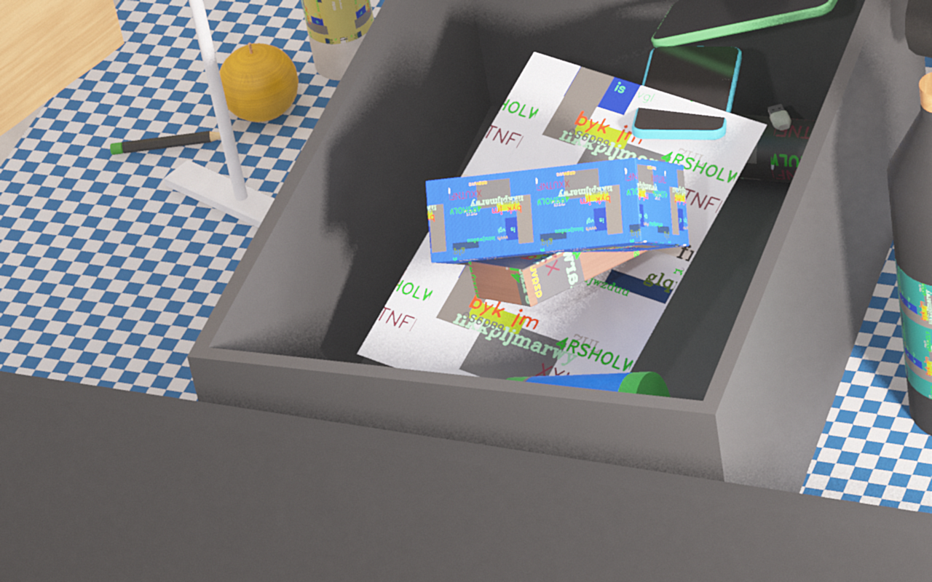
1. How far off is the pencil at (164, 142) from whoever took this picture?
It's 3.35m away.
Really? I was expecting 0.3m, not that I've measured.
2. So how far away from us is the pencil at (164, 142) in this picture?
Roughly 3.35m.
